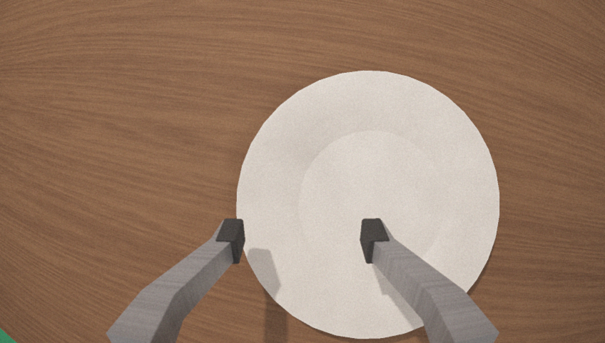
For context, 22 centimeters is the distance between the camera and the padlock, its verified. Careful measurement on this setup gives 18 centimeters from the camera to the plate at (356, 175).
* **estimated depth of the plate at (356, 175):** 18 centimeters
